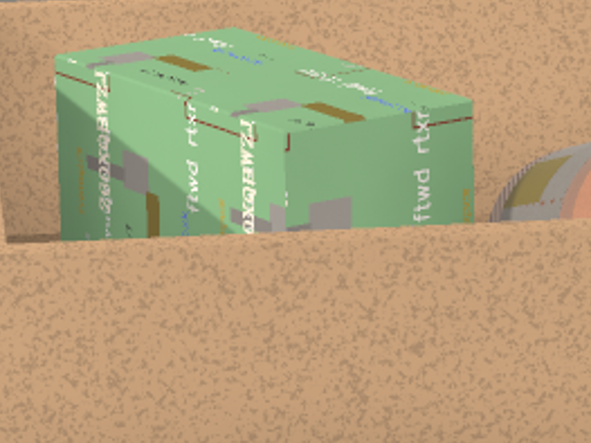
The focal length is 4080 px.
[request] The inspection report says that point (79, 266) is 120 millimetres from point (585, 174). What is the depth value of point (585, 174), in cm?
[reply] 87.7 cm.
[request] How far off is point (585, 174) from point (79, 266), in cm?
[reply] 12 cm.
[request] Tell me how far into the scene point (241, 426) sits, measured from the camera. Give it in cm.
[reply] 83.6 cm.
